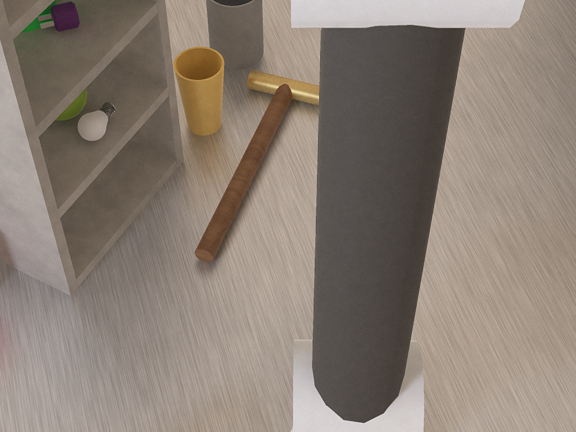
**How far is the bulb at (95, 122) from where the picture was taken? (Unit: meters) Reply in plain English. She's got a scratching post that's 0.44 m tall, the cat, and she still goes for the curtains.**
Roughly 1.254 meters from the viewpoint.

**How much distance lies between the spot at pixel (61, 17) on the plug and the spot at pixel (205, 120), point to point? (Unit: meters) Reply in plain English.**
About 0.321 meters.

